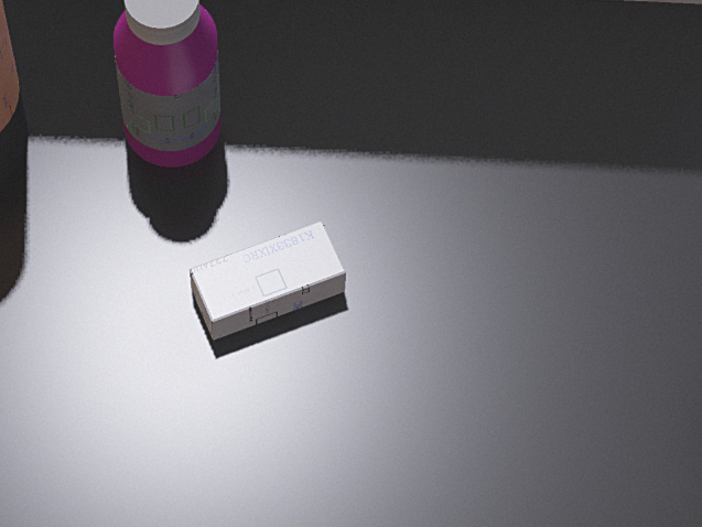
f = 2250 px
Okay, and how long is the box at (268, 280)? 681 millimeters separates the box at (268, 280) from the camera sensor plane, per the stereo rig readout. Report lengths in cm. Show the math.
Depth ≈ 68.1 cm, as given
Opposite edges: (198, 305), (336, 254)
Apparent size = sqrt((336 - 198)^2 + (305 - 254)^2) = 147 px
Physical size = depth * apparent size / focal length = 68.1 * 147 / 2250 = 4.4 cm
